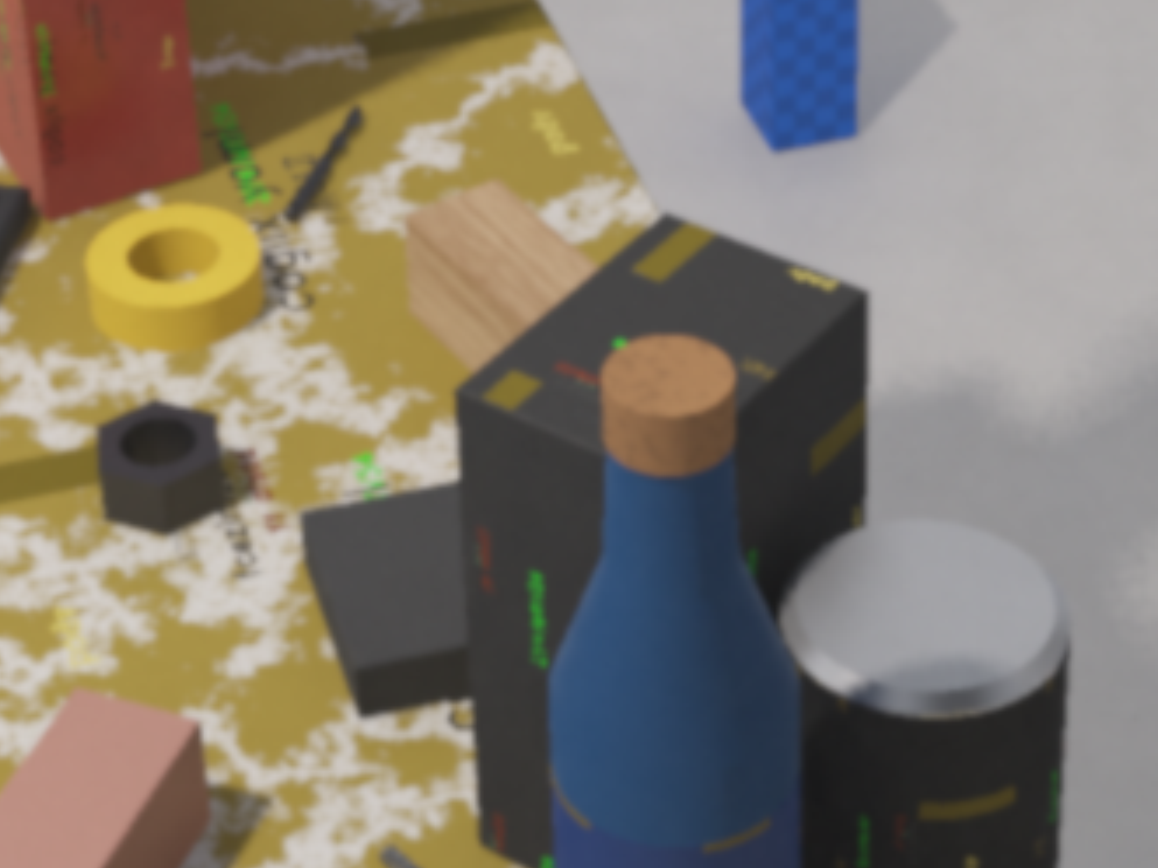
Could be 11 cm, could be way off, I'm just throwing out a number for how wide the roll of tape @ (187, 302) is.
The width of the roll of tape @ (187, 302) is 5.8 cm.
